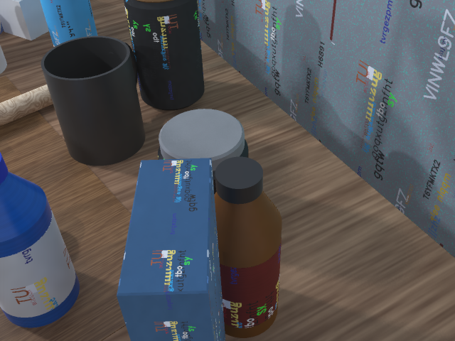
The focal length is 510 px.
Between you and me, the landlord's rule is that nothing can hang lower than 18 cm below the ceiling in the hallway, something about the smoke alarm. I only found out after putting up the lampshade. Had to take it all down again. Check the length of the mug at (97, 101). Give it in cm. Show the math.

Depth ≈ 54.9 cm
Edges: (80, 38), (119, 161)
Size in pixels = √((119 − 80)² + (161 − 38)²) = 129 px
Physical size = depth × size in pixels / focal length = 54.9 × 129 / 510 = 13.9 cm
